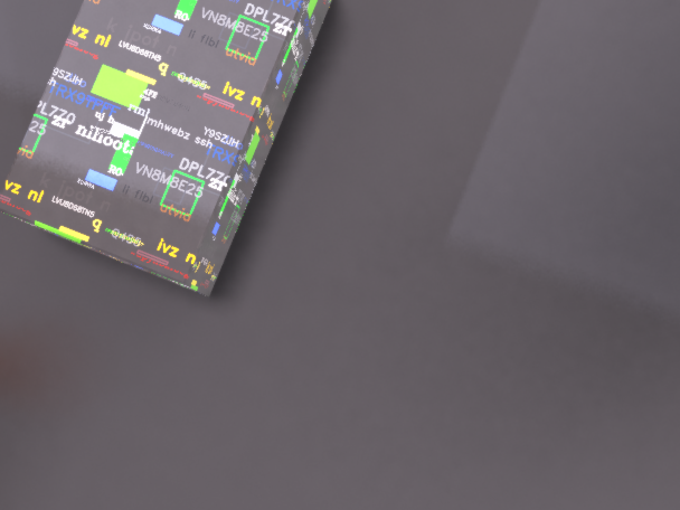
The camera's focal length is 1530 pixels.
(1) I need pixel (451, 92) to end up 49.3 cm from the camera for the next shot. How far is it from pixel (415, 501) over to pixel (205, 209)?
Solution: Just about 14.2 cm.
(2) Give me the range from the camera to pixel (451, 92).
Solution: That's 58.6 cm.
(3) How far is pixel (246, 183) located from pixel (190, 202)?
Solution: I get 4.8 cm.
